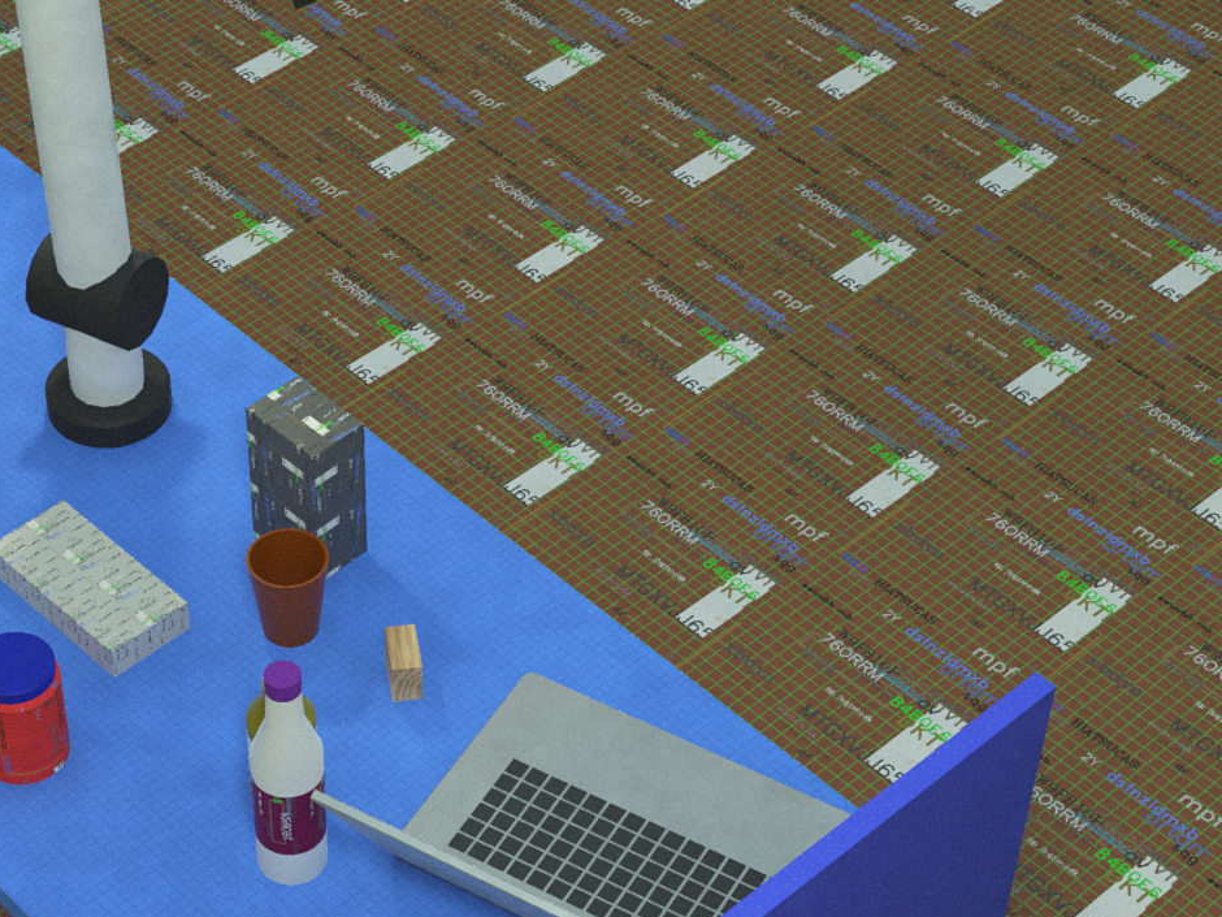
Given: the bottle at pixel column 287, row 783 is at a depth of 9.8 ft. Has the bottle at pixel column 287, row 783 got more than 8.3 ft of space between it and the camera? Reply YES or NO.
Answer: YES
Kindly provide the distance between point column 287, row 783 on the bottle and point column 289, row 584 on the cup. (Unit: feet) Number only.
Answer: 1.4
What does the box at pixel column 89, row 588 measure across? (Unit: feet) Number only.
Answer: 0.4
